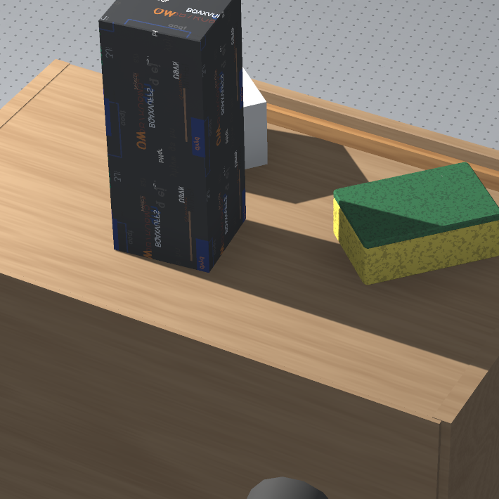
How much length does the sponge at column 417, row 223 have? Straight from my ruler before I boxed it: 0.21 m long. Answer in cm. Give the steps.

Actual span = 21.0 cm, as given
No estimate is needed, so the answer is 21.0 cm.
